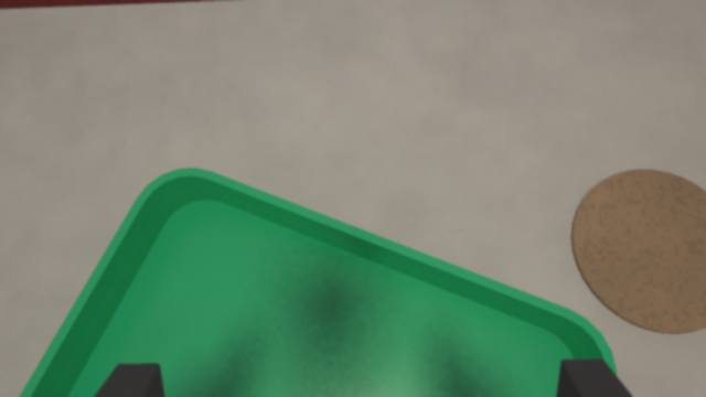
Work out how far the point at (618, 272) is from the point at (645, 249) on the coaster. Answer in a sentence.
The distance from the point at (645, 249) on the coaster to the point at (618, 272) is 1in.

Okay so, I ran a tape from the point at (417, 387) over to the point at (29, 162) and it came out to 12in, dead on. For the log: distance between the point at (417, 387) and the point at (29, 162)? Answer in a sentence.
Going straight from the point at (417, 387) to the point at (29, 162) covers 12in.

